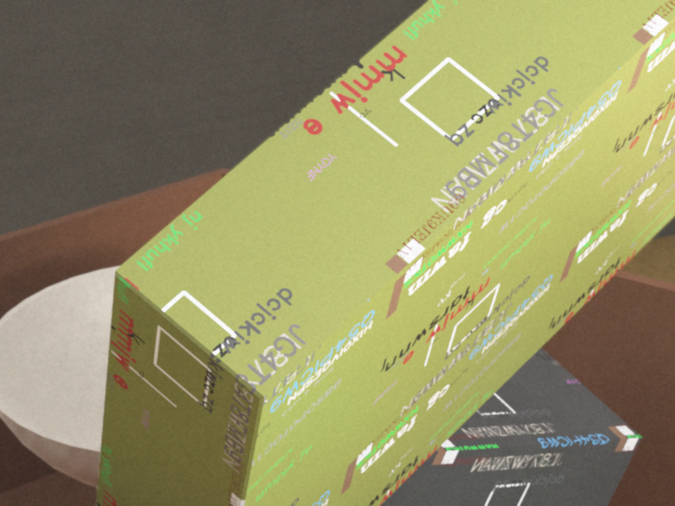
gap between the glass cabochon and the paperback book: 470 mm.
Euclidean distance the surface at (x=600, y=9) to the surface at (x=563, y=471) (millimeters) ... 278
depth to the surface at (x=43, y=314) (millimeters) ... 1148
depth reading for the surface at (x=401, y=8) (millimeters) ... 3597
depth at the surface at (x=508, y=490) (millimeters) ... 1001
